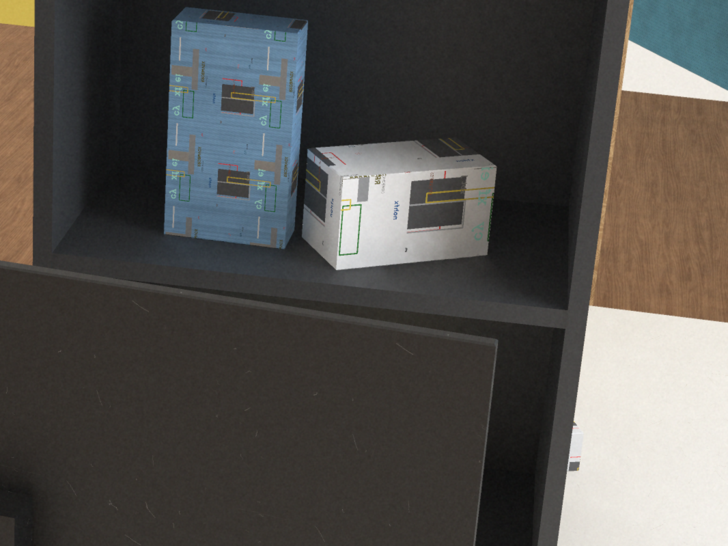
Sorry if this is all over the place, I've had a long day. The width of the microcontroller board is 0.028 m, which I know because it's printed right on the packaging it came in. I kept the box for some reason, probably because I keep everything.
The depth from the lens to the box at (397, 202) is 1.3 m.
